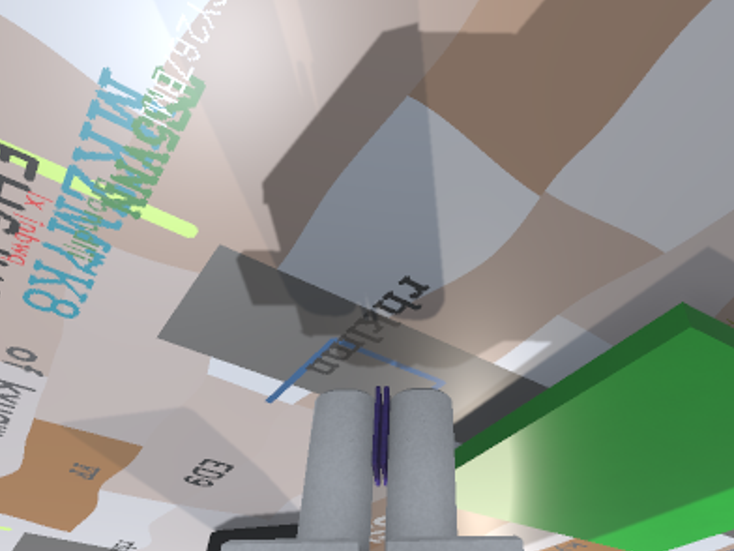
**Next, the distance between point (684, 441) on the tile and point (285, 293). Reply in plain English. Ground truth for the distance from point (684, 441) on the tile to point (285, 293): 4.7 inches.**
Taking depth into account, point (684, 441) on the tile and point (285, 293) are 4.7 inches apart.

